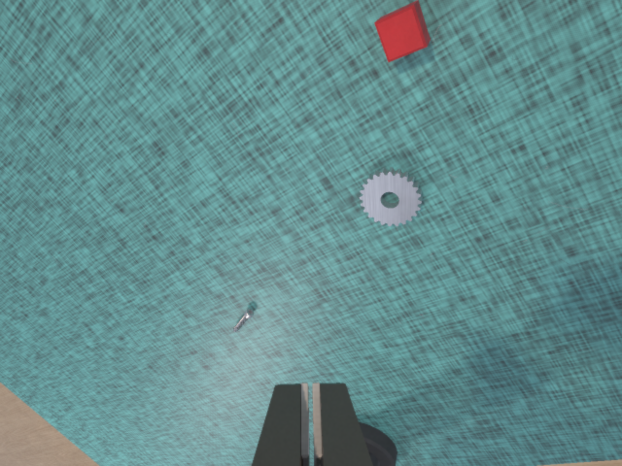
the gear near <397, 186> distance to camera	0.334 m
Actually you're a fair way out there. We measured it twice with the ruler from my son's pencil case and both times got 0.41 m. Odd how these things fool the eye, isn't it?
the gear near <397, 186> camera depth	0.41 m
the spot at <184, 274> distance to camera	0.586 m
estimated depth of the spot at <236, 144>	0.451 m
